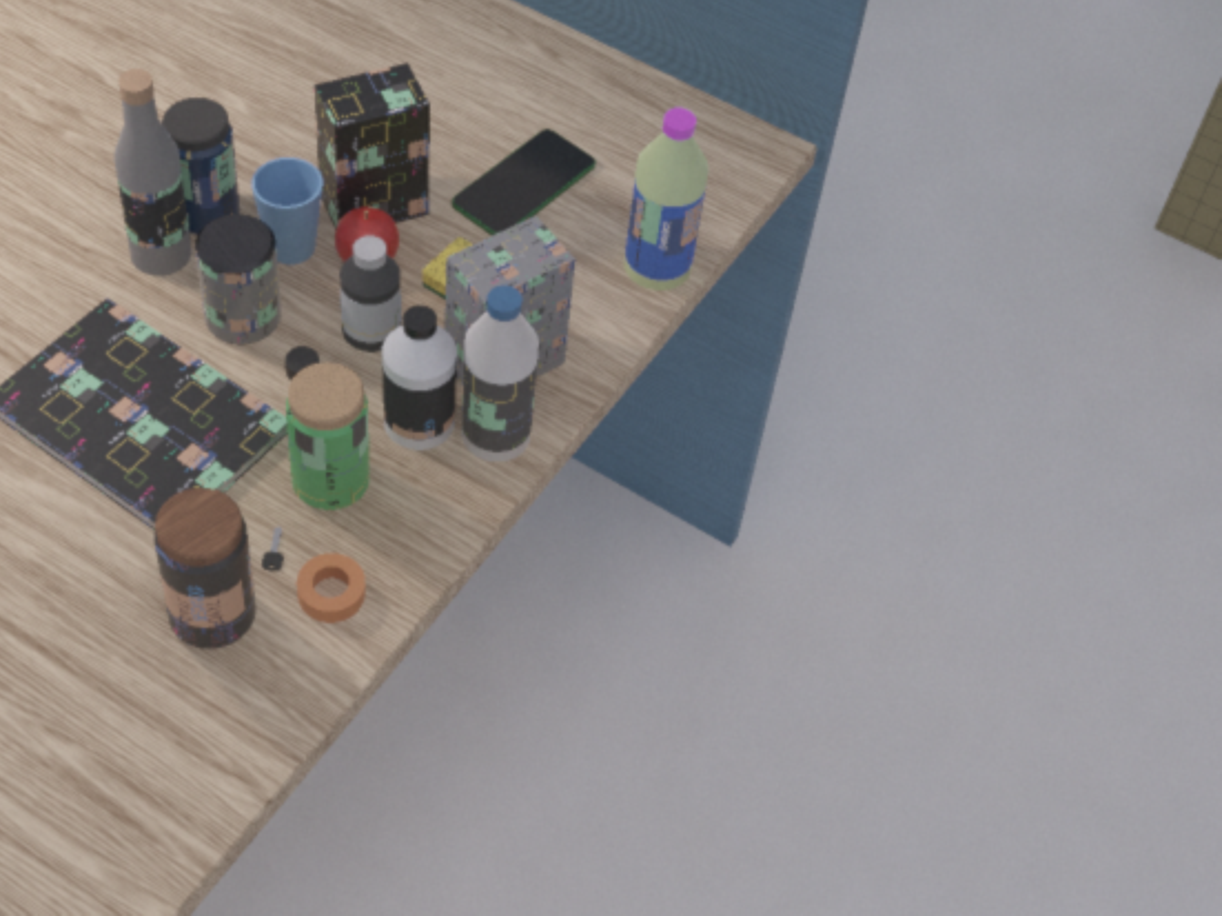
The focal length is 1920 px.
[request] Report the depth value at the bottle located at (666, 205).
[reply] 5.9 feet.
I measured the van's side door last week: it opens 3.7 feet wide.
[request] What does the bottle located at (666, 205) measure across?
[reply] 0.2 feet.
